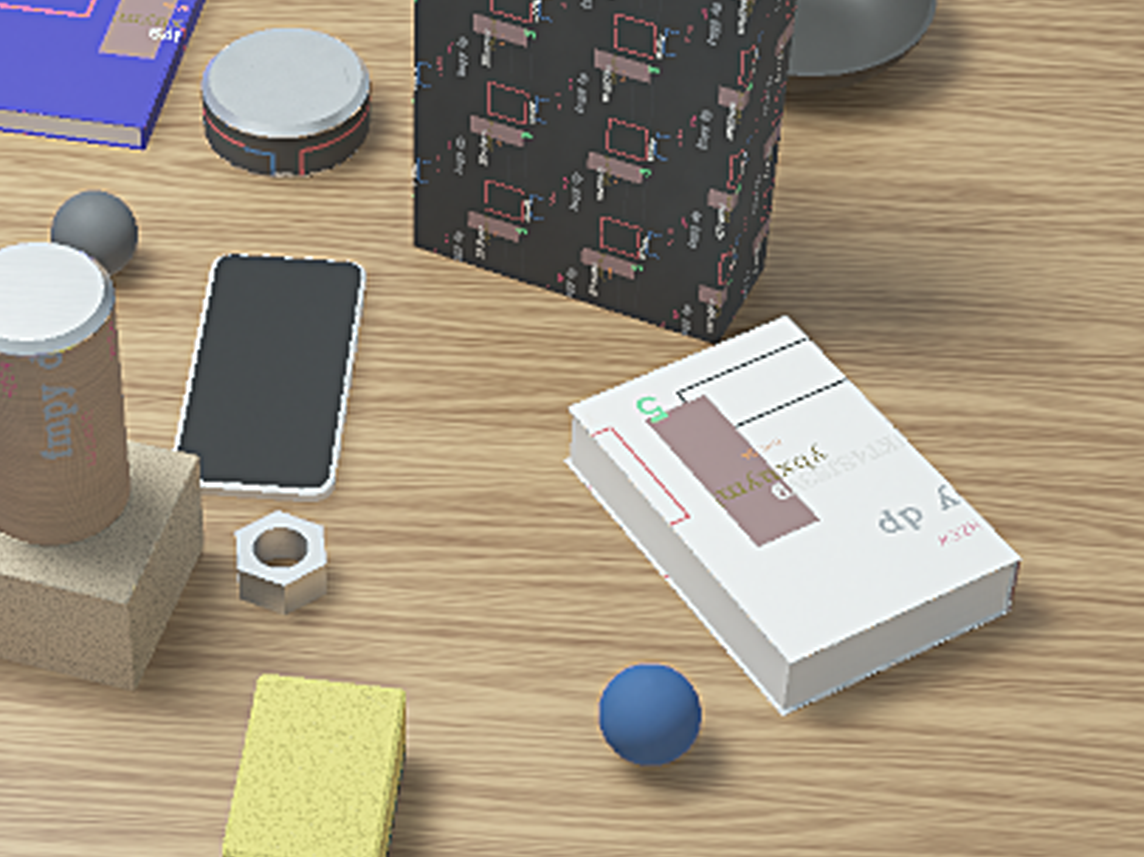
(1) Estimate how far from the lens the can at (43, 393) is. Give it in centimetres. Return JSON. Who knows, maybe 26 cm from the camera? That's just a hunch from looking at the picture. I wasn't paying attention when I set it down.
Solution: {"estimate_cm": 128}
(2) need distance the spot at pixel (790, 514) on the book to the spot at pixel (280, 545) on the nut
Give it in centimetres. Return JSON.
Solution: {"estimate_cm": 22}
